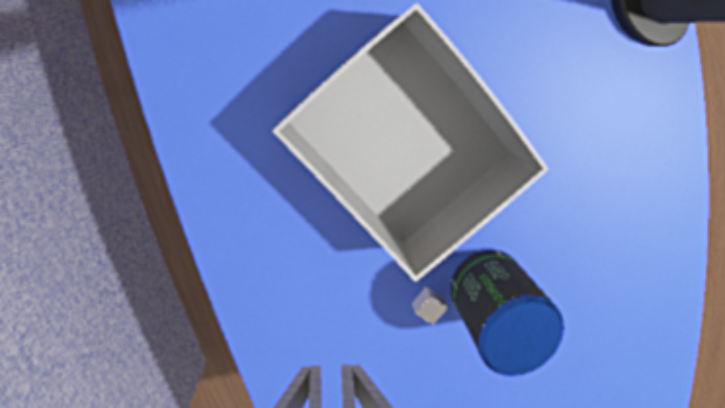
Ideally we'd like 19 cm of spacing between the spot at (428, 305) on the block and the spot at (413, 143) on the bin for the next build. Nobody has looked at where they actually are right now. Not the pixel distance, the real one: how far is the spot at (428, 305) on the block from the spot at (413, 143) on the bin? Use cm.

14.8 cm or so.

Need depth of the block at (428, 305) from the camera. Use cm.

That's 45 cm.

